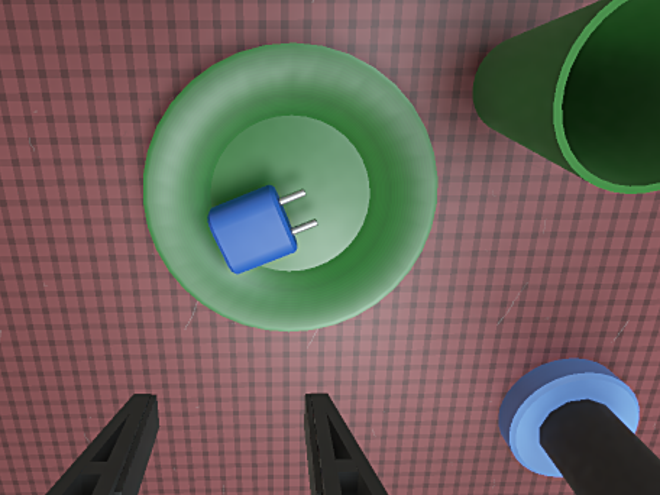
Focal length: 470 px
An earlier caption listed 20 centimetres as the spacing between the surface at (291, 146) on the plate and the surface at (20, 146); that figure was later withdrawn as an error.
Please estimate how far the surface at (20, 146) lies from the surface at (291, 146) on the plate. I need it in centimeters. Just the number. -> 15.6
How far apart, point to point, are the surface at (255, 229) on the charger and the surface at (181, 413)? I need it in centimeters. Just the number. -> 16.3
